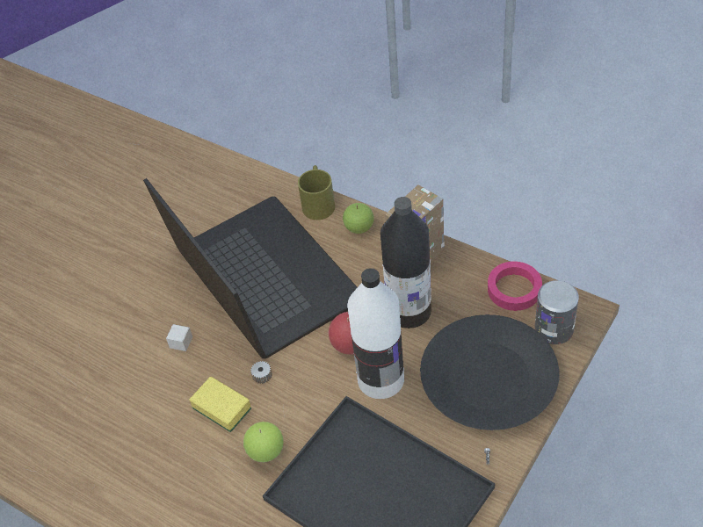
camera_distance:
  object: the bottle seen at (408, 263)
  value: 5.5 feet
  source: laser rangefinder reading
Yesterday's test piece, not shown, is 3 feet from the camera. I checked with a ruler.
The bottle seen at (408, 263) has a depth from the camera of 5.5 feet.
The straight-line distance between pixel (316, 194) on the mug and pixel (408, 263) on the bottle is 1.1 feet.
